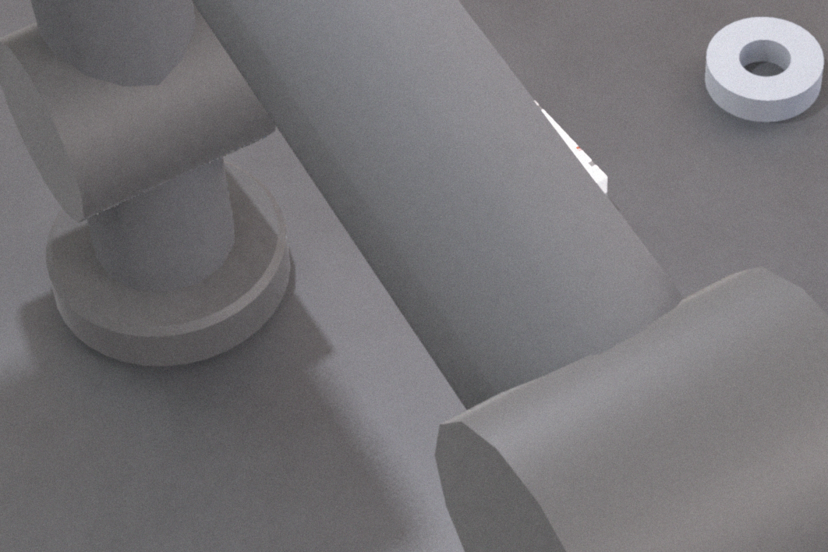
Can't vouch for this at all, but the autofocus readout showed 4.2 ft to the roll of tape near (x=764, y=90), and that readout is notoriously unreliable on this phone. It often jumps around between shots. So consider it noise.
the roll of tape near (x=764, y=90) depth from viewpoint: 4.7 ft
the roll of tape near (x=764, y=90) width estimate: 0.2 ft
